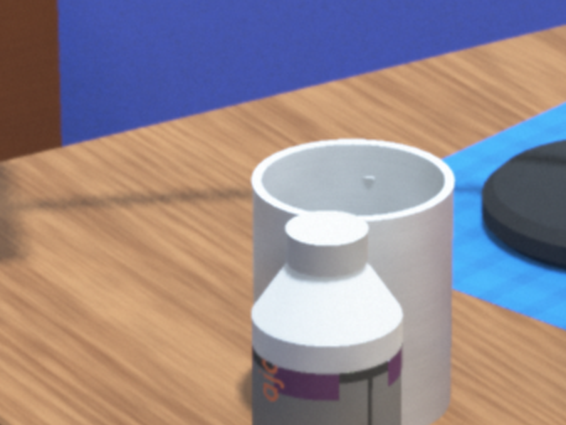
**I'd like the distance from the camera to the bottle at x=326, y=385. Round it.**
Somewhere near 1.5m.

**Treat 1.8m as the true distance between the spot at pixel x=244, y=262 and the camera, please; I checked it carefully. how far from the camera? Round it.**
That's given as 1.8m.

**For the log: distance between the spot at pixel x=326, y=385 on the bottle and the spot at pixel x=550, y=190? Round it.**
Straight line: 0.3m.

